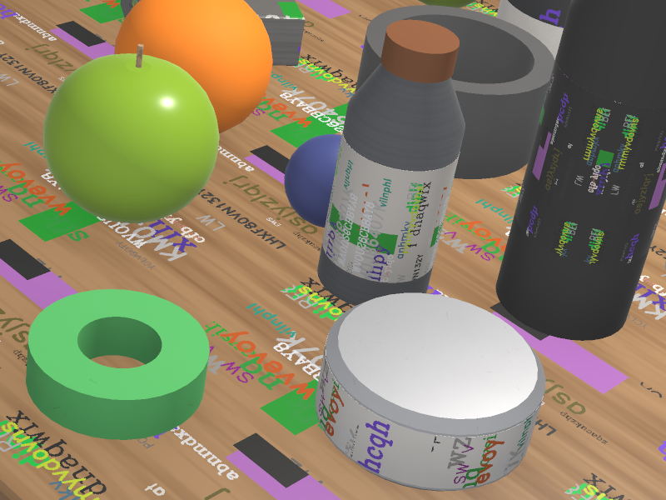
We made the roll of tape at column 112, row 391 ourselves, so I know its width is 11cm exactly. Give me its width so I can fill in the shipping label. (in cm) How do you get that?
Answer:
Physical size ≈ 11.0 cm, as given
So the width is 11.0 cm.
